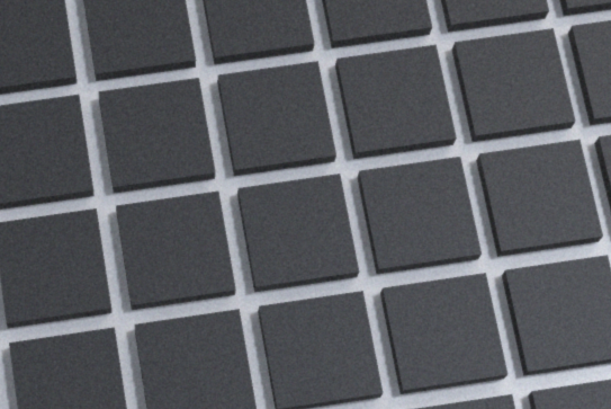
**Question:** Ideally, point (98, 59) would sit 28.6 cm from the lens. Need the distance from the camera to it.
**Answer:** Roughly 27.9 cm.

